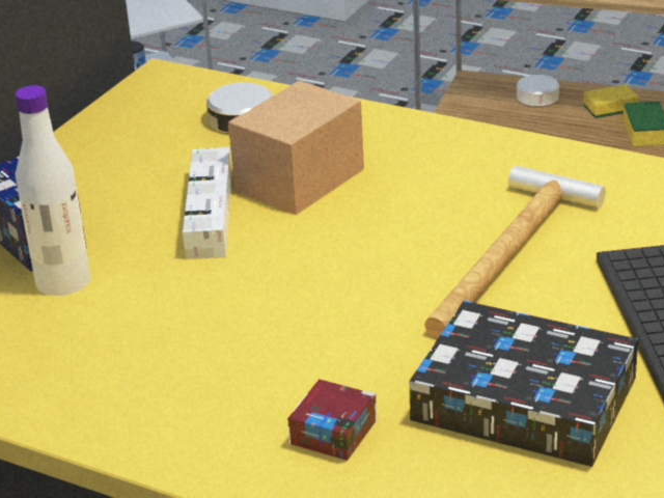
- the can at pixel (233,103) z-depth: 195 cm
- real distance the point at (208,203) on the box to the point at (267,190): 9 cm
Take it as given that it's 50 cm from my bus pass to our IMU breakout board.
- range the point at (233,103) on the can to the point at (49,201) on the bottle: 41 cm
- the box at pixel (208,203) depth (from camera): 174 cm
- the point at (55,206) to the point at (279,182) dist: 28 cm
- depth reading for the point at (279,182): 177 cm
